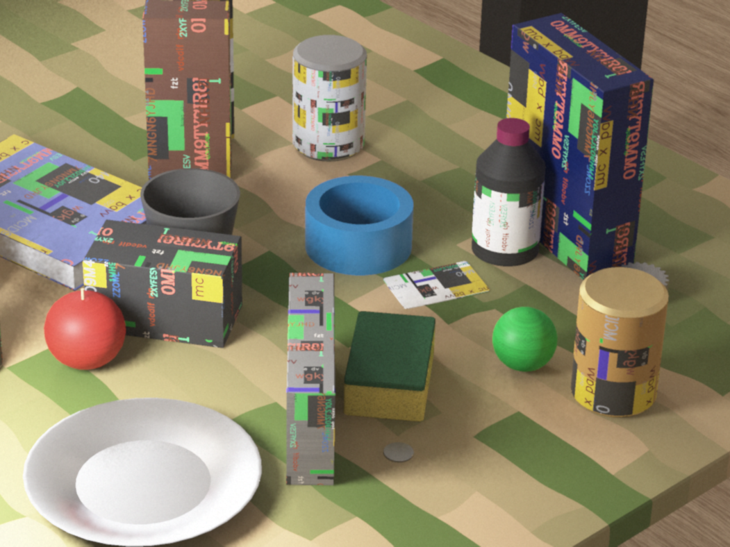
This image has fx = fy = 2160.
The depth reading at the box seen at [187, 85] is 209 centimeters.
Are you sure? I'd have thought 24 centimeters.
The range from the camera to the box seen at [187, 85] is 209 centimeters.
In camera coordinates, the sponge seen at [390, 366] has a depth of 183 centimeters.
